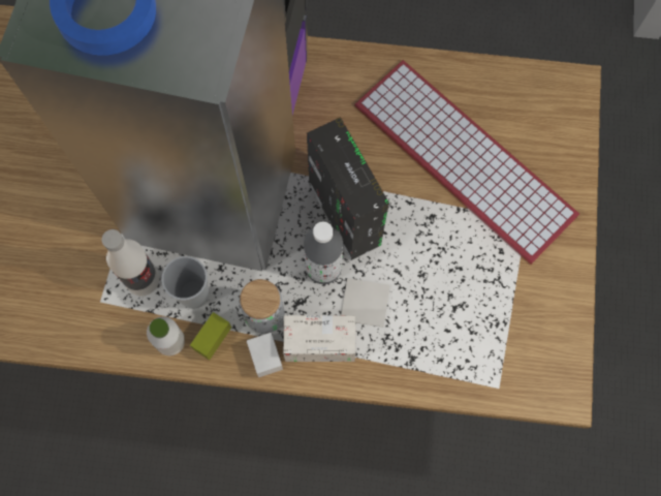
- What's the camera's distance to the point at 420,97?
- 65 inches
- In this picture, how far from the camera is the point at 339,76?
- 66.2 inches
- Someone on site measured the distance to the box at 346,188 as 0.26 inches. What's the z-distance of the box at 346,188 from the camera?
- I think there's been a mix-up: it looks like 54.2 inches, not 0.26 inches.
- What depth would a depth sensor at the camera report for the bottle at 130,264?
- 55.4 inches
